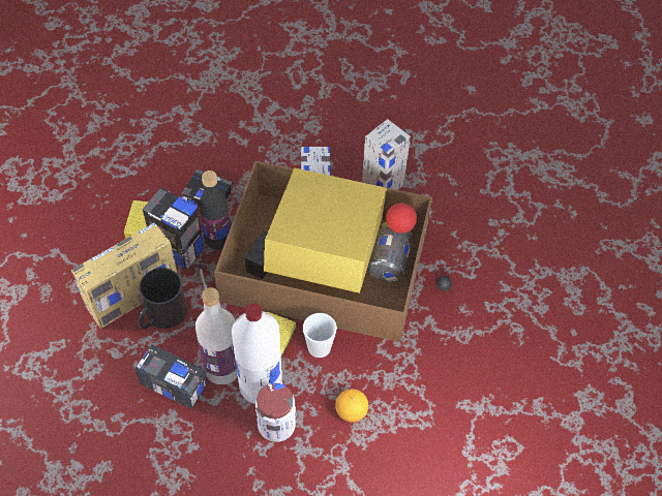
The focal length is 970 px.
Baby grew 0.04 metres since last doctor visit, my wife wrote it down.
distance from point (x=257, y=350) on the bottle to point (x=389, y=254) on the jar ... 0.43 metres
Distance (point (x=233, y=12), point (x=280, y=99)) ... 0.33 metres
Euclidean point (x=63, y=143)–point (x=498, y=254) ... 1.06 metres
